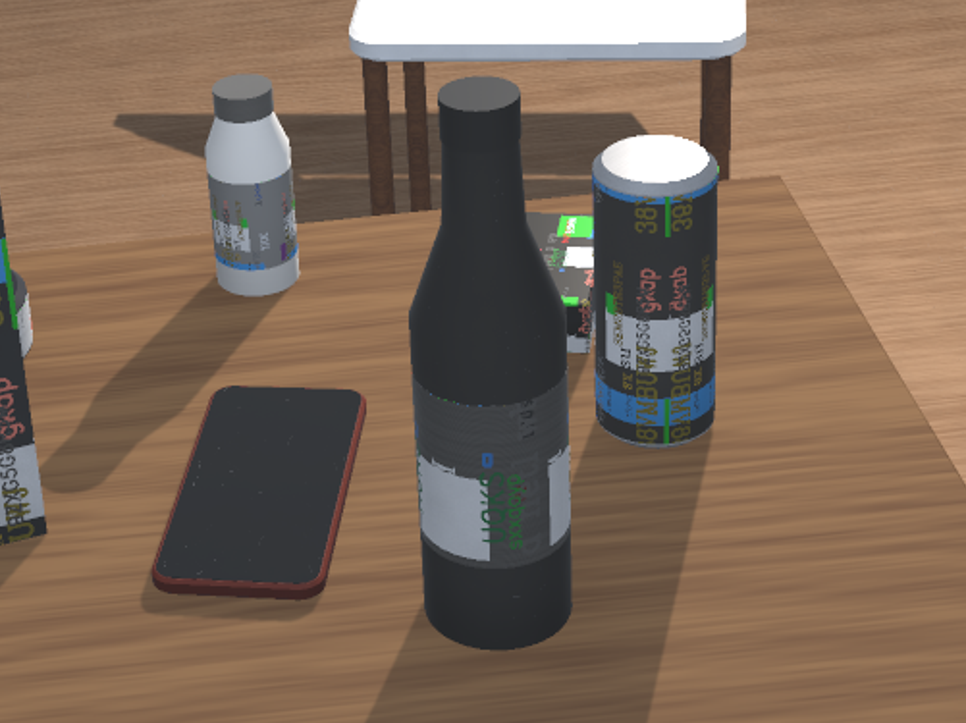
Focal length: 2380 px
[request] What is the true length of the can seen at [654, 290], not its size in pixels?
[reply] 14 cm
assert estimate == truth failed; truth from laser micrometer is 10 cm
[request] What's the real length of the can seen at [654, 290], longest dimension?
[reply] 10 cm
